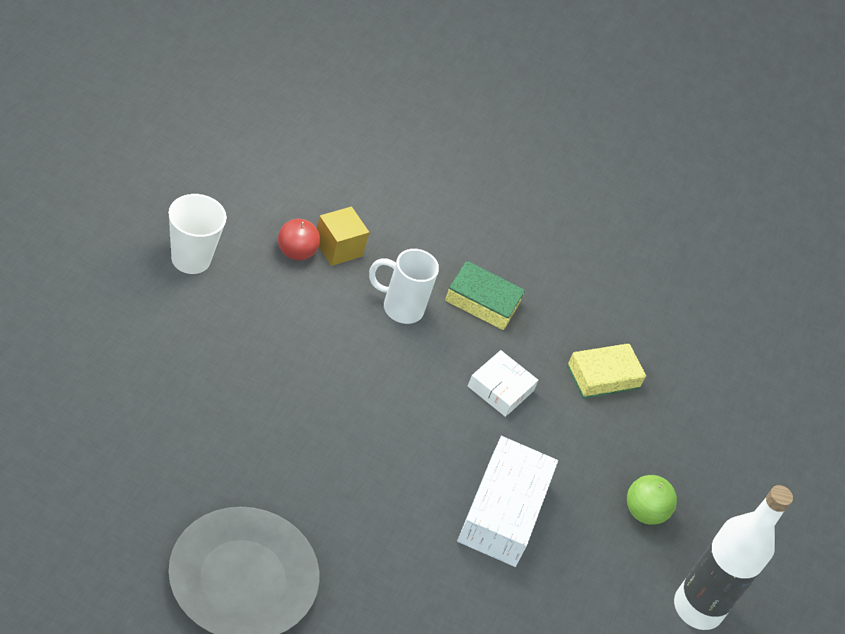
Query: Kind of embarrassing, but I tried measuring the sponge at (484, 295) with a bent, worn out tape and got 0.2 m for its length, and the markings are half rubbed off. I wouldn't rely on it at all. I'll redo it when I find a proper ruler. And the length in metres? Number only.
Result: 0.11
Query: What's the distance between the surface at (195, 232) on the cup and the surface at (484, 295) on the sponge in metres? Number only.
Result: 0.47
